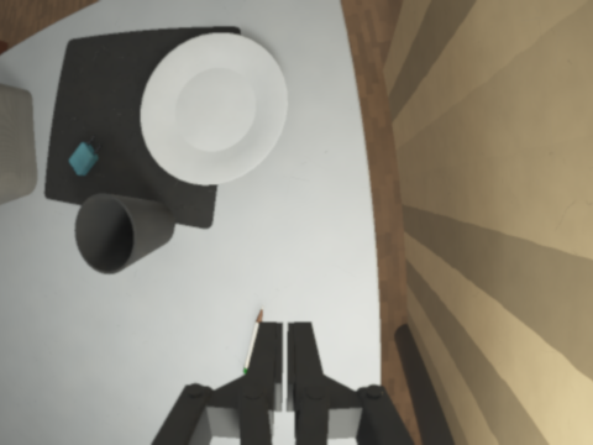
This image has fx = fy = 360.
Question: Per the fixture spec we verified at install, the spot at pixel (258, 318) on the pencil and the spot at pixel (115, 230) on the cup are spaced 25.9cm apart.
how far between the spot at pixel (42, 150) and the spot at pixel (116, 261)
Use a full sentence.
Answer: A straight line from the spot at pixel (42, 150) to the spot at pixel (116, 261) would be 33.9cm long.

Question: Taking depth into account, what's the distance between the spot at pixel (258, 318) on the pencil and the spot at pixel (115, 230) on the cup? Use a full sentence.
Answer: The vector from the spot at pixel (258, 318) on the pencil to the spot at pixel (115, 230) on the cup has a length of 25.9cm.

